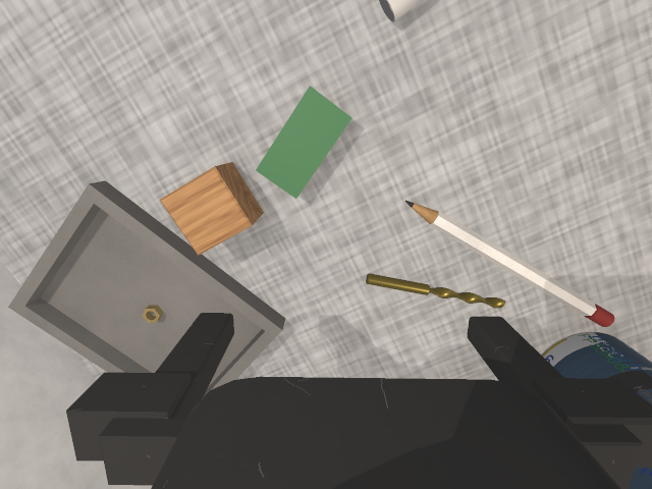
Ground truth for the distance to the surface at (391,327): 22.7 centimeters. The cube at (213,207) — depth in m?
Around 0.173 meters.
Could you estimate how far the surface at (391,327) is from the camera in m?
0.227 meters.
